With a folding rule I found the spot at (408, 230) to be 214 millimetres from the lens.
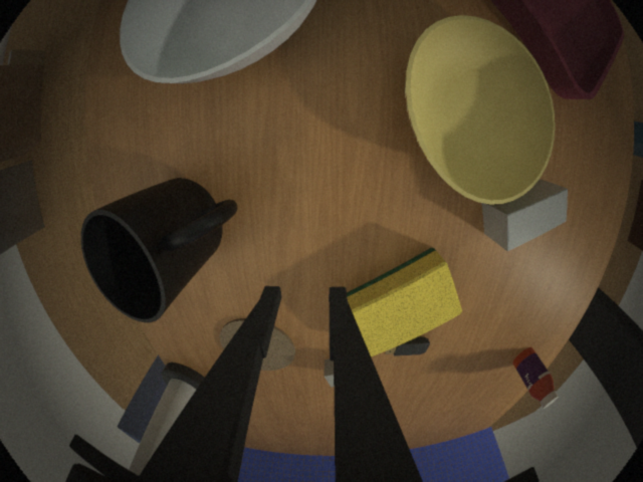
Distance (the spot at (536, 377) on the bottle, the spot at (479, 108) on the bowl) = 452 millimetres
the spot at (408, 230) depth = 214 millimetres
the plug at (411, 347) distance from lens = 263 millimetres
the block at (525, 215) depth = 156 millimetres
